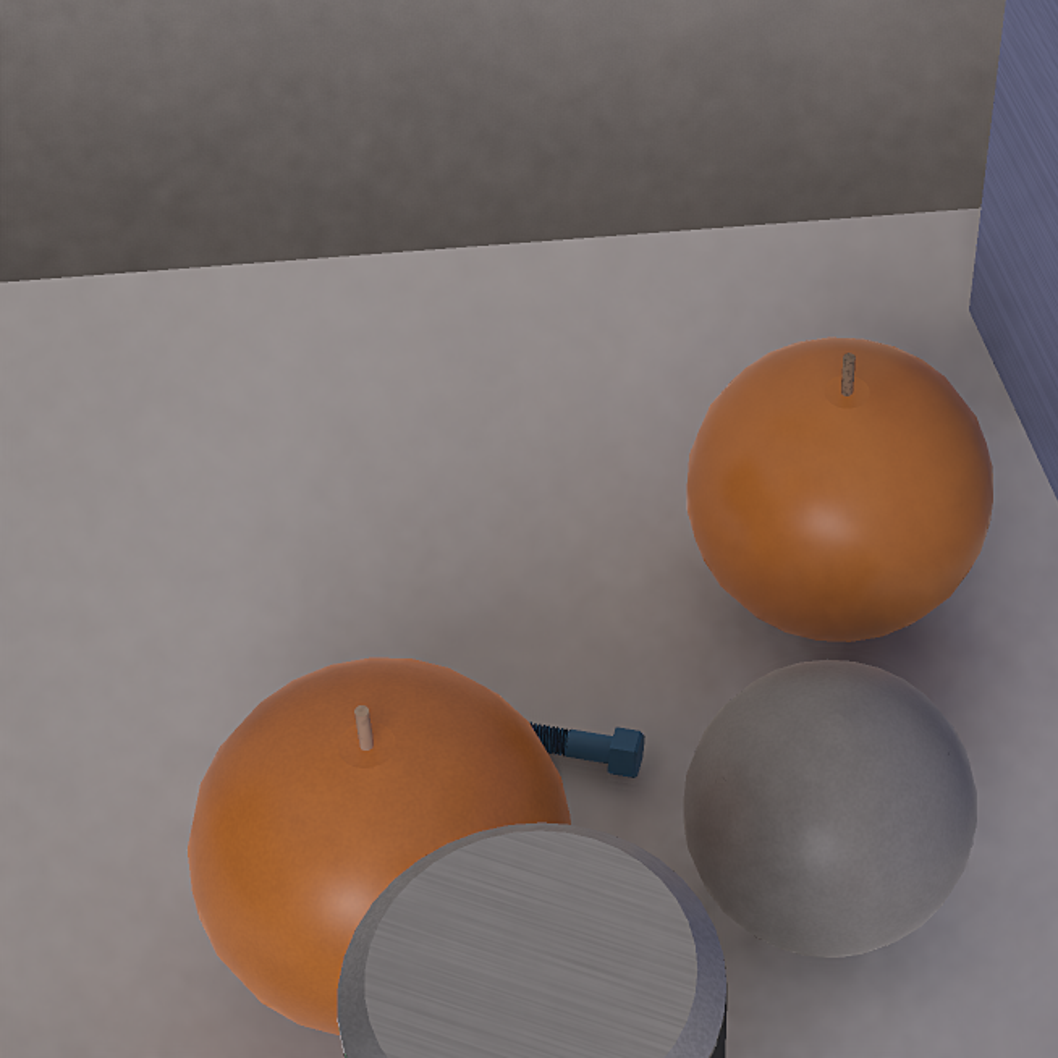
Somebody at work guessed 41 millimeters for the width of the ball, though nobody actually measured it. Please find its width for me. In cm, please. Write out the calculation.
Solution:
Distance from the camera ≈ 48.0 cm
Opposite edges: (683, 808), (976, 808)
Apparent size = 976 − 683 = 293 px
Focal length ≈ 2550 px
Physical size = distance from the camera × apparent size / focal length = 48.0 × 293 / 2550 = 5.5 cm
